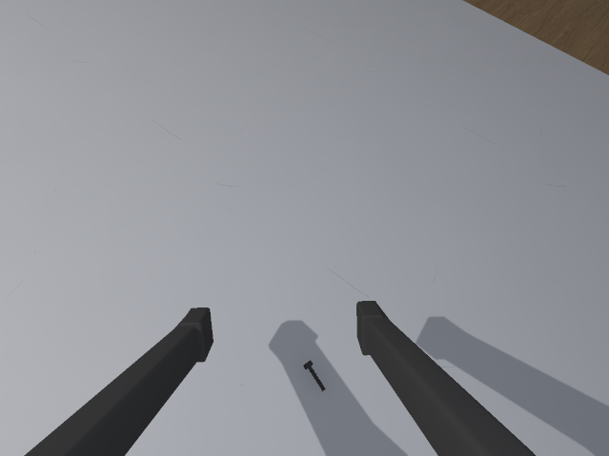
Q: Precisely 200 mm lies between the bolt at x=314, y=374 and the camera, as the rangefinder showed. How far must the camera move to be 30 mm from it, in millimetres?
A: 170 mm
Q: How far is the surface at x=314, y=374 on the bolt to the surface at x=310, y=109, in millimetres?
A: 218 mm
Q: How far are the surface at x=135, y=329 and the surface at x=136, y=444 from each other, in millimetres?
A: 60 mm
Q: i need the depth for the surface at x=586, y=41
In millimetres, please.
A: 1613 mm
